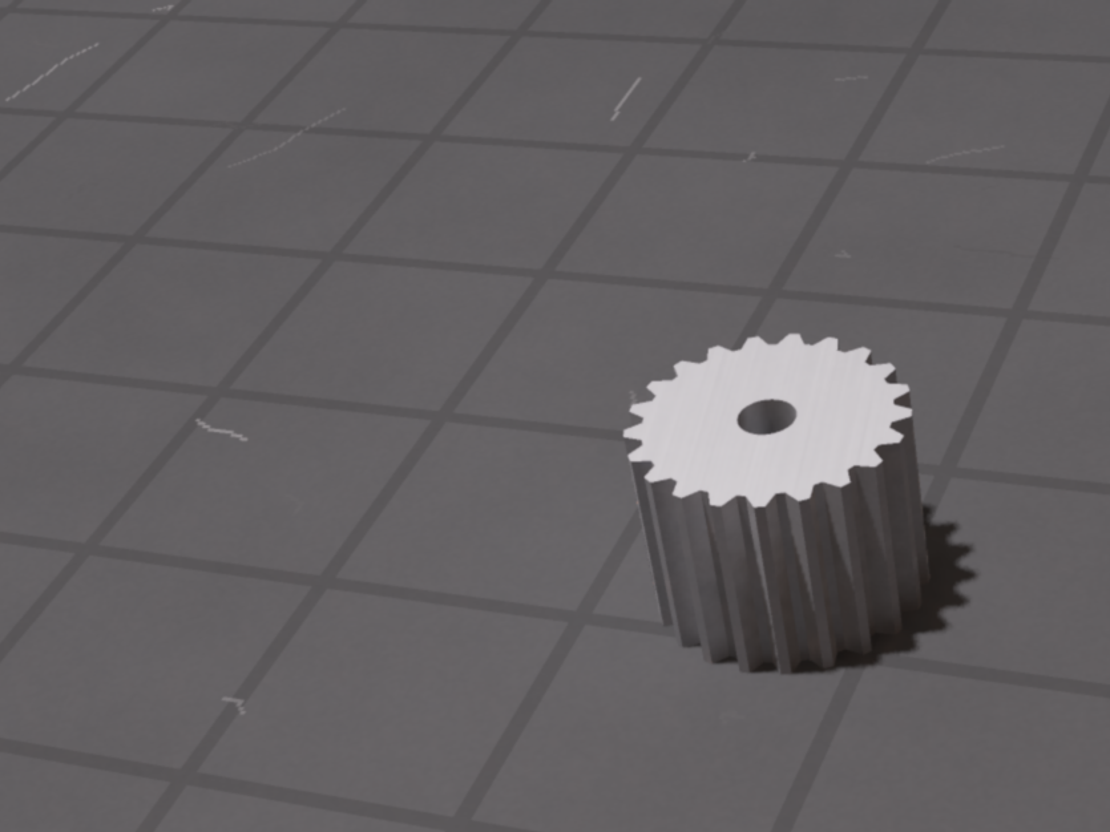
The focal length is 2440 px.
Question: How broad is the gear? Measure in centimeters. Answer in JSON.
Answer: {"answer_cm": 2.7}

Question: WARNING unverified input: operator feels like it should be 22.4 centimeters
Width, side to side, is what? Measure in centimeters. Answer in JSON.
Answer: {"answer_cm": 2.7}

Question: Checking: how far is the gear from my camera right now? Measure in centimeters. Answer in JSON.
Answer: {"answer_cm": 23.2}

